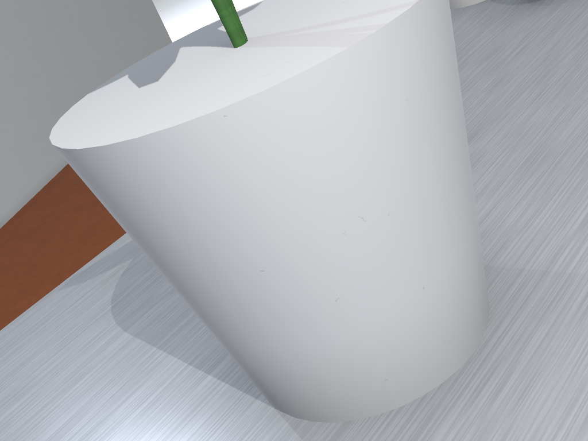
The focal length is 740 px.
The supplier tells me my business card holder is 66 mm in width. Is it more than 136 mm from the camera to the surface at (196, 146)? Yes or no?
yes
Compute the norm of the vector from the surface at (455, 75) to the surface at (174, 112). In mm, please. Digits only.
86
